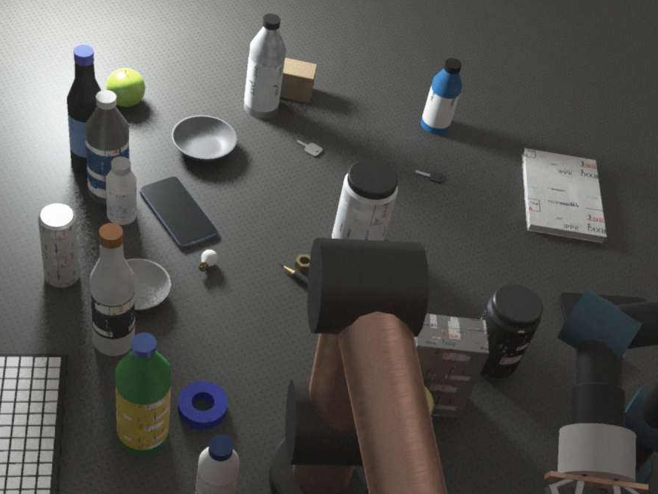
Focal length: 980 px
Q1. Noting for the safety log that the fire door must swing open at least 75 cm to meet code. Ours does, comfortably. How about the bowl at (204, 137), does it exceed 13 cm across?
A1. No.

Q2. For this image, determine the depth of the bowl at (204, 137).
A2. 173 cm.

